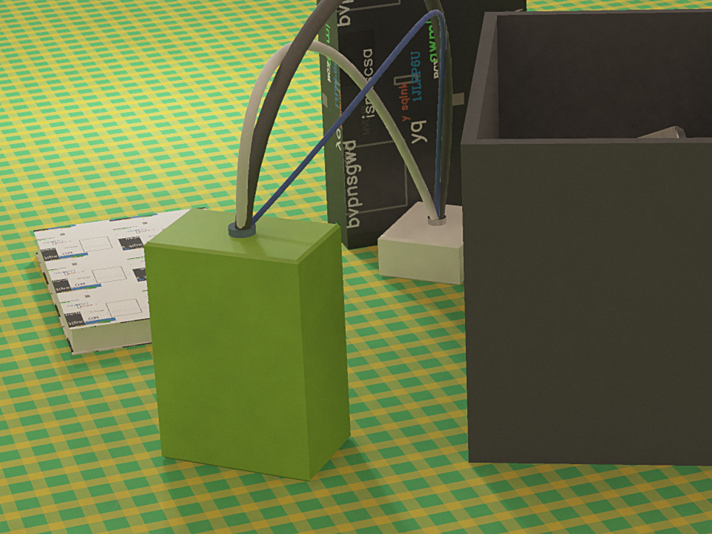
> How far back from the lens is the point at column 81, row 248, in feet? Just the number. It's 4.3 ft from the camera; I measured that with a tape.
4.3
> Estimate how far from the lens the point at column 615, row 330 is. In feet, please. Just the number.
3.4
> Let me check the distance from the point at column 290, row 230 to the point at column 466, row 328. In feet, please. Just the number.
0.3
